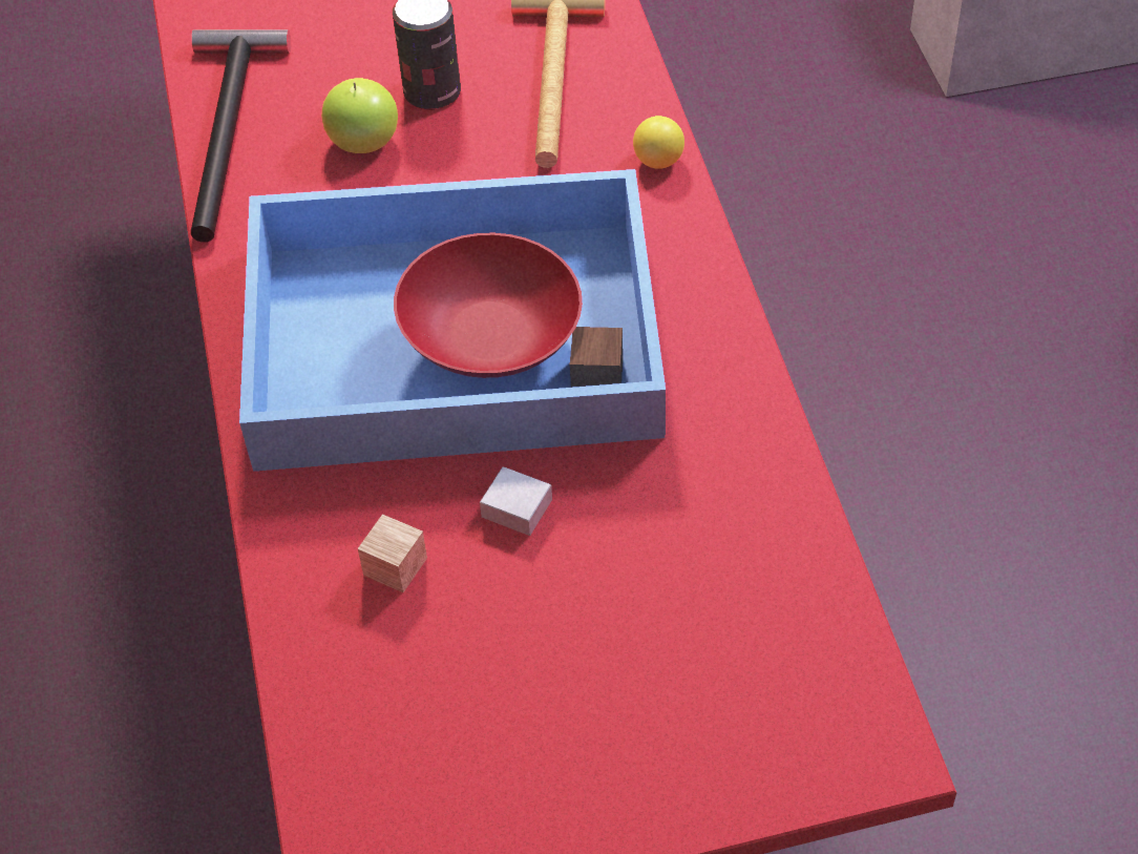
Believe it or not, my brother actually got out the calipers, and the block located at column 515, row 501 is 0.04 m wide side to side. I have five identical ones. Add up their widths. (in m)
0.2
